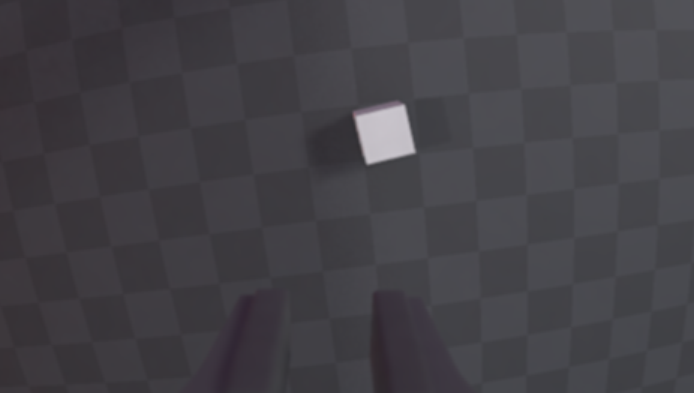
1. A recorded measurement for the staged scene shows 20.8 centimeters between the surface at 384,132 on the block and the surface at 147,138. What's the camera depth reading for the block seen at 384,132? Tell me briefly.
It's 46.2 centimeters away.
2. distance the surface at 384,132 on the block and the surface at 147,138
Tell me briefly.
20.8 centimeters, going by the figure you gave.
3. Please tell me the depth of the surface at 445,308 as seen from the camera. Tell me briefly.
That's 54.5 centimeters.
